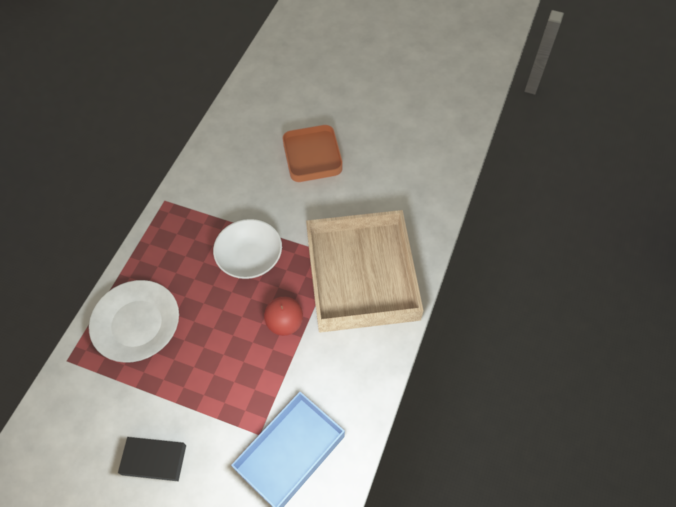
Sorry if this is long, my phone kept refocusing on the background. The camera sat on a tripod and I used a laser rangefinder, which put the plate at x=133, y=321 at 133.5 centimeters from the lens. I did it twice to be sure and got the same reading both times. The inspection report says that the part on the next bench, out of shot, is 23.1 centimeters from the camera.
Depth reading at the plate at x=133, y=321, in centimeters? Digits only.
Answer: 133.5
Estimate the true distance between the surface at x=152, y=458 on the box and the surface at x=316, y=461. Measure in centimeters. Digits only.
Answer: 30.2
